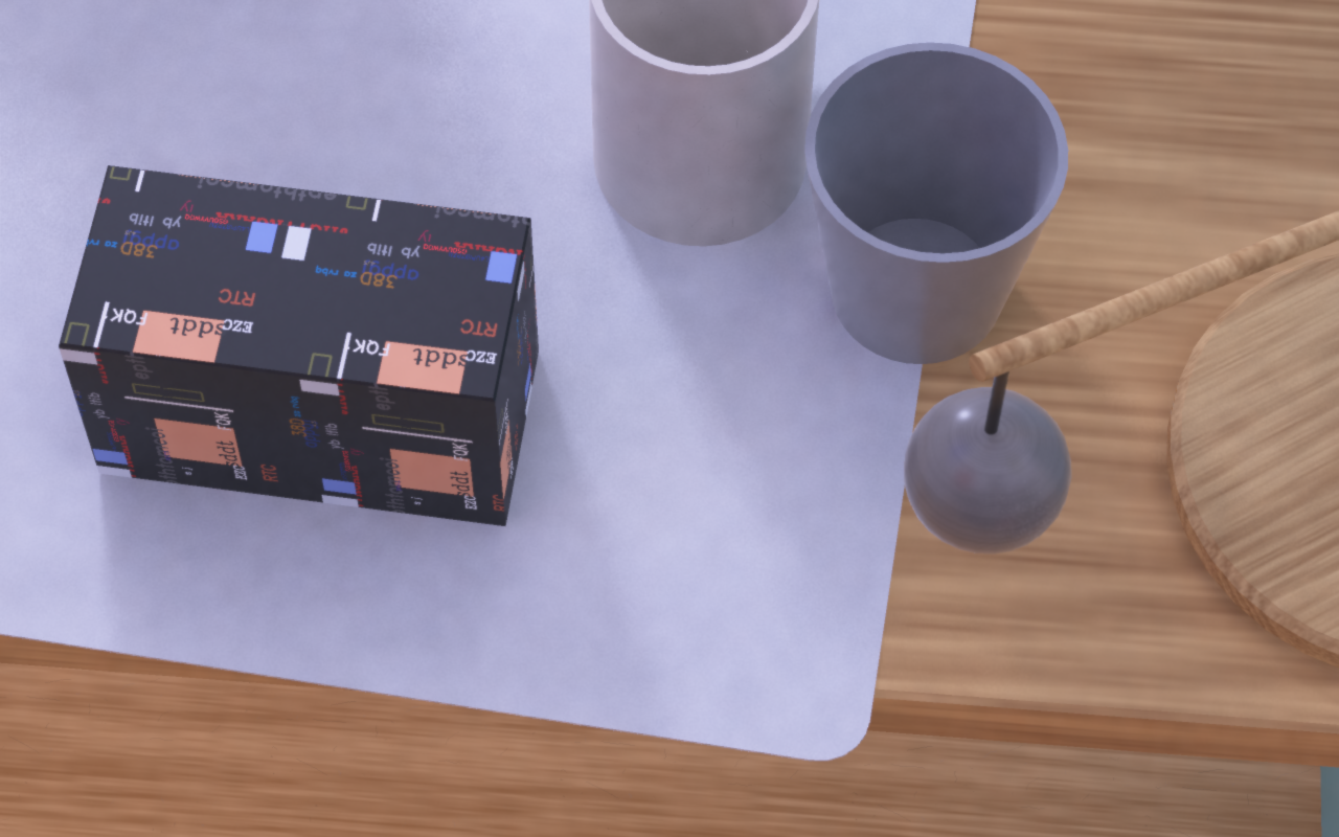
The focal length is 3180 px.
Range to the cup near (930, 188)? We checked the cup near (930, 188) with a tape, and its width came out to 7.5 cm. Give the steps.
True span ≈ 7.5 cm (from the question)
Edge pixels: (806, 140), (1030, 252)
Span in the image = √((1030 − 806)² + (252 − 140)²) = 250 px
Distance from the camera = focal length × true span / span in the image = 3180 × 7.5 / 250 = 95.4 cm
